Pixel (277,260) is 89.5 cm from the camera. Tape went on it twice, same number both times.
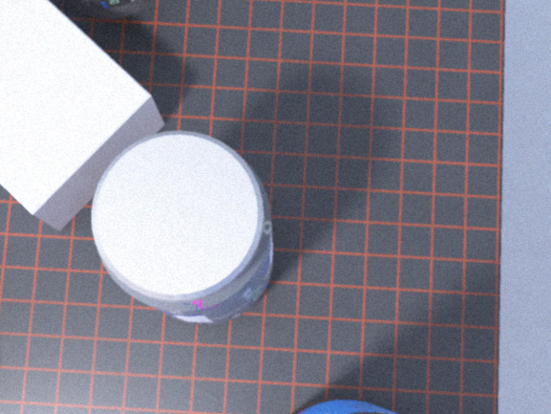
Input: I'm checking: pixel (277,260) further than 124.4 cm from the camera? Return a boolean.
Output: False
